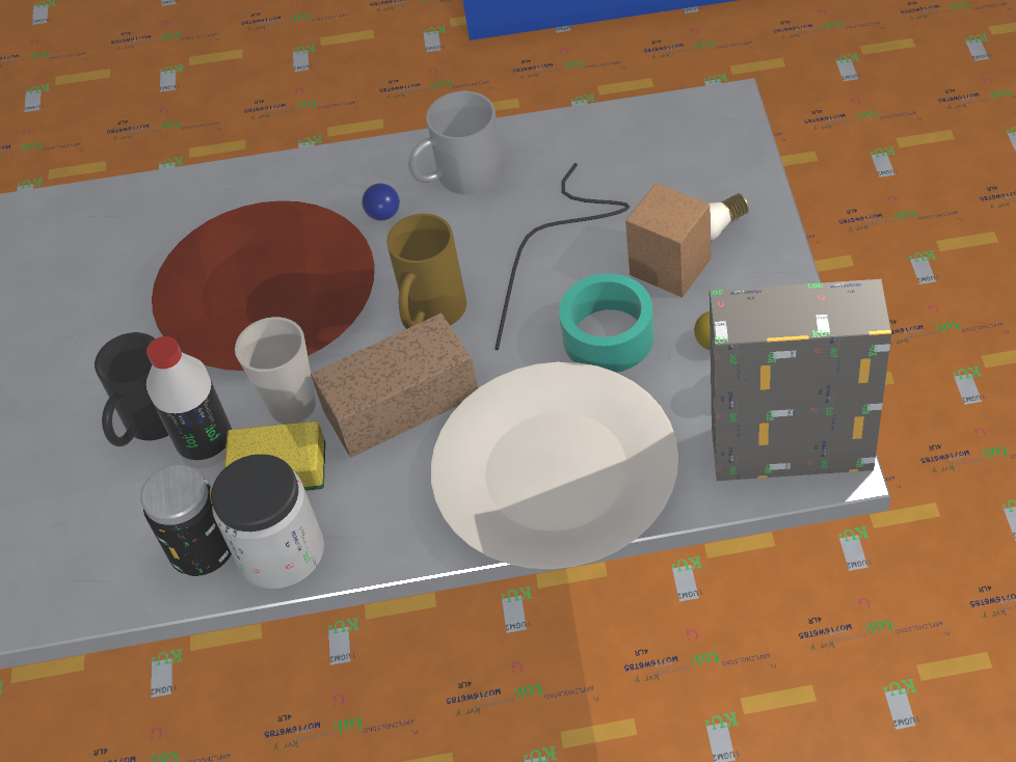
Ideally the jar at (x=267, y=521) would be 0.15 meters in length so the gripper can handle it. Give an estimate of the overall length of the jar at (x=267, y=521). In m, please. 0.14 meters
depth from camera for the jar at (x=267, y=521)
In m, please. 1.46 meters
